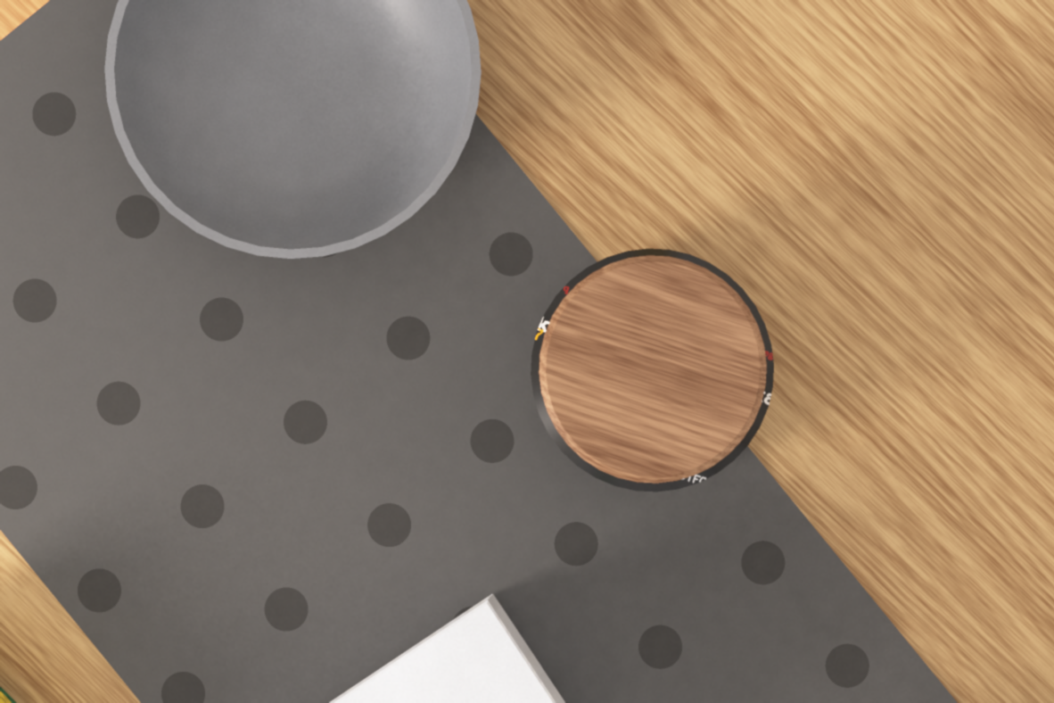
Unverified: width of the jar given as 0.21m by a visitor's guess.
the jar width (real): 0.07m
